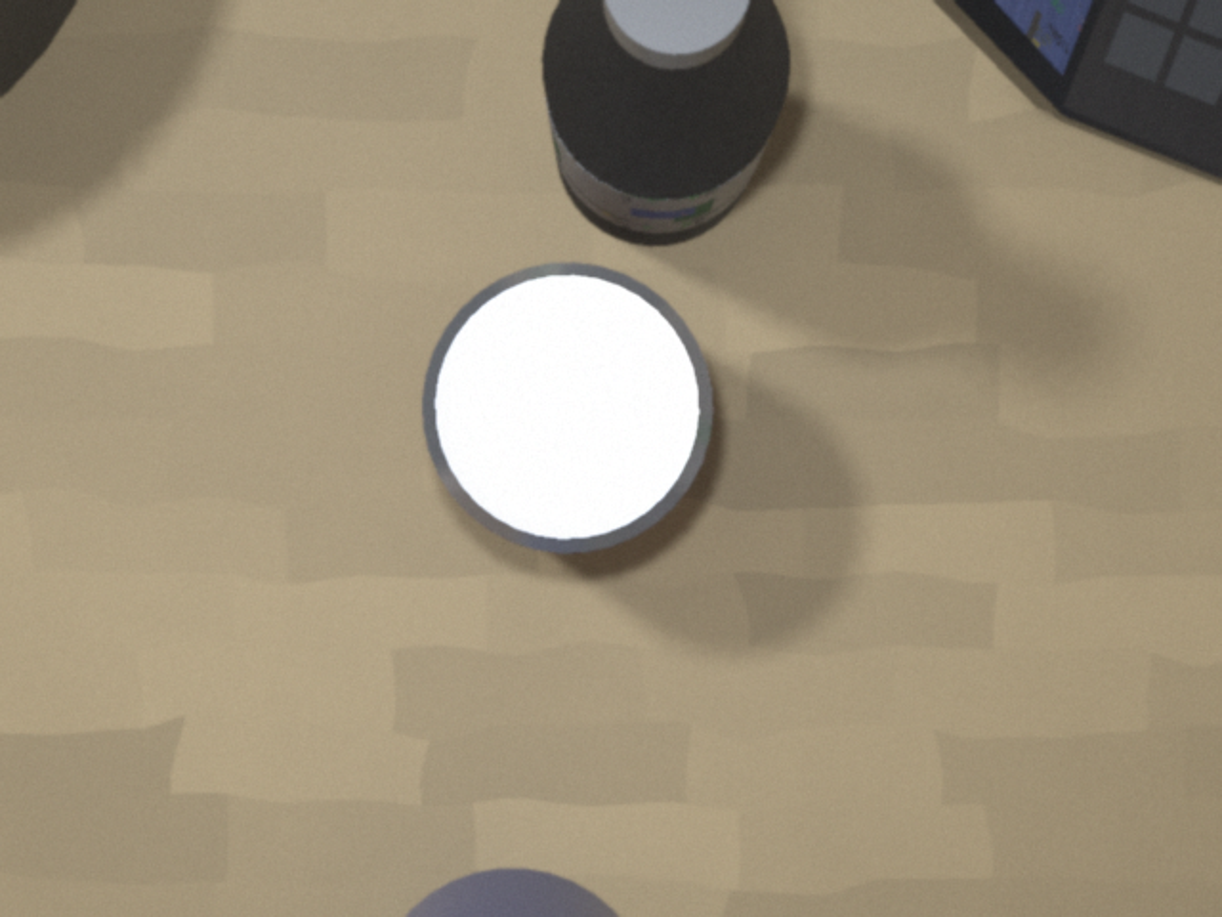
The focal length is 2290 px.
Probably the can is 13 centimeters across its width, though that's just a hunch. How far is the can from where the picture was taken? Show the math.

Real size ≈ 7.3 cm
Edges: (422, 407), (711, 407)
Size in the image = 711 - 422 = 289 px
Depth = focal length · real size / size in the image = 2290 · 7.3 / 289 = 57.8 cm
